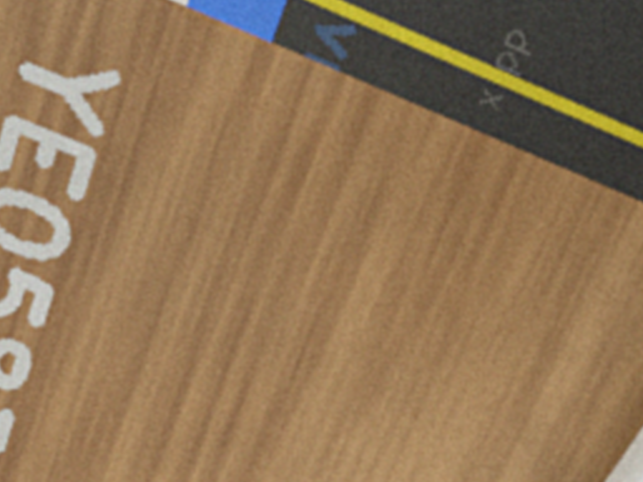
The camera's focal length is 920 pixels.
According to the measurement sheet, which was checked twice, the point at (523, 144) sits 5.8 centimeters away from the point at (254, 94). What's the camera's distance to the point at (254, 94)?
The depth is 20.2 centimeters.

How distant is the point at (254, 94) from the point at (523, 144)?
No need to estimate: it's 5.8 centimeters.

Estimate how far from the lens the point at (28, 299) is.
The camera is 21.9 centimeters from the point at (28, 299).

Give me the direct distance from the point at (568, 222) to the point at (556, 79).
It comes to 3.1 centimeters.

